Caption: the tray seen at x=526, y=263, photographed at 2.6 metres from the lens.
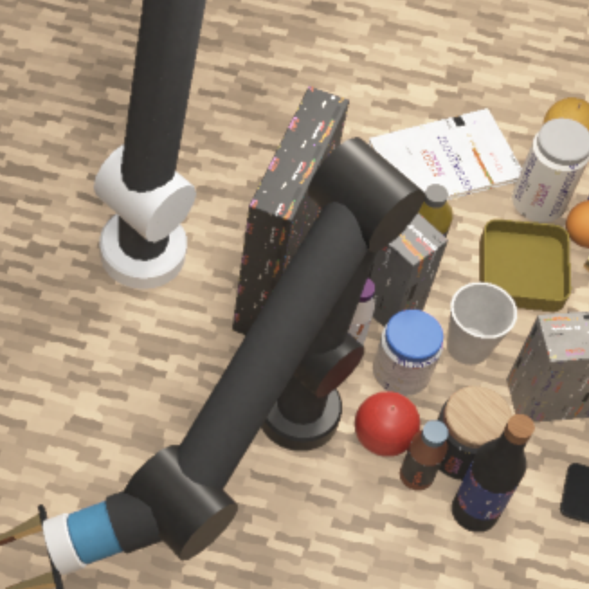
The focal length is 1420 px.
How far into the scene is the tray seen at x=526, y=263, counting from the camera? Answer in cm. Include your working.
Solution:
Distance from the camera = 260.0 cm (given)
No estimate is needed, so the answer is 260.0 cm.
